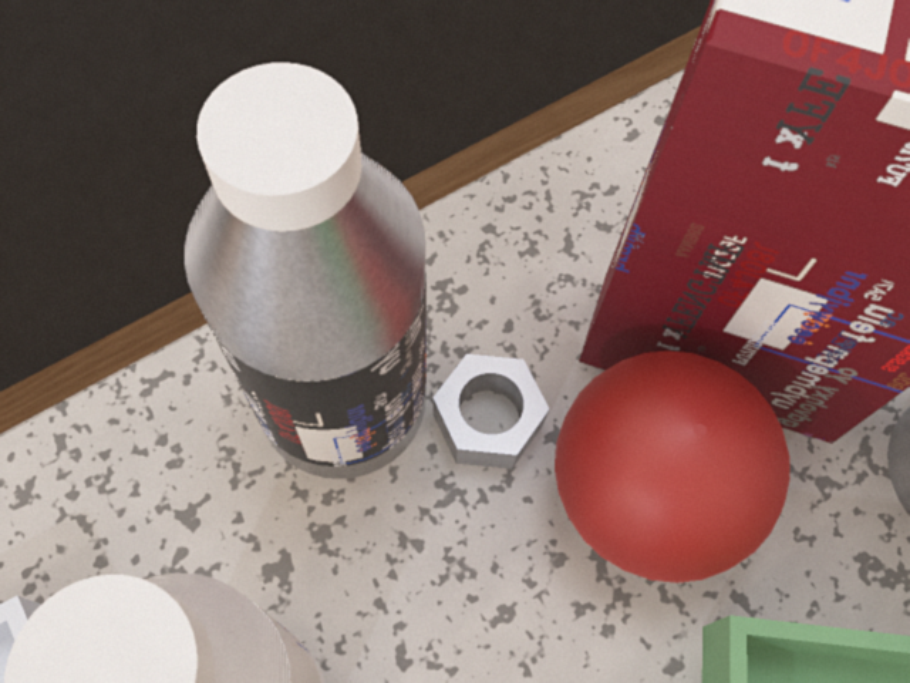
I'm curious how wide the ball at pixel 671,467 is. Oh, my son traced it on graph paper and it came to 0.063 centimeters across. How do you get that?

0.063 centimeters can't be right, so I'll go by the picture.
Distance from the camera ~ 26.2 cm
Endpoints: (560, 429), (784, 504)
Span in the image = sqrt((784 - 560)**2 + (504 - 429)**2) = 236 px
Focal length ~ 940 px
Physical span = distance from the camera * span in the image / focal length = 26.2 * 236 / 940 = 6.6 cm
